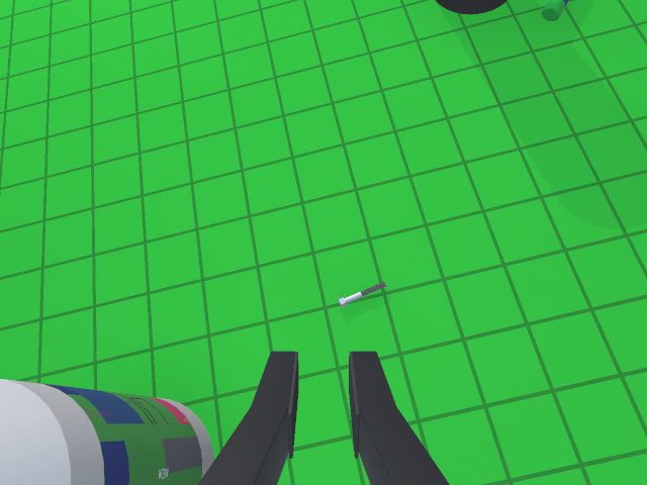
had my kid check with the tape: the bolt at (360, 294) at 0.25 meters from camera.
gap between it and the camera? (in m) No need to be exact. 0.25
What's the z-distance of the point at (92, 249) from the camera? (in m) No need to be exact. 0.29
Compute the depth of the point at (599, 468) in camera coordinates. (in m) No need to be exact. 0.21
